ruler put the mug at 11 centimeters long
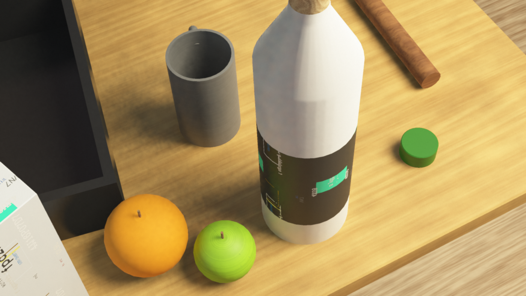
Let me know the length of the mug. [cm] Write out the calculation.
Actual size = 11.0 cm (from the question)
No estimate is needed, so the answer is 11.0 cm.
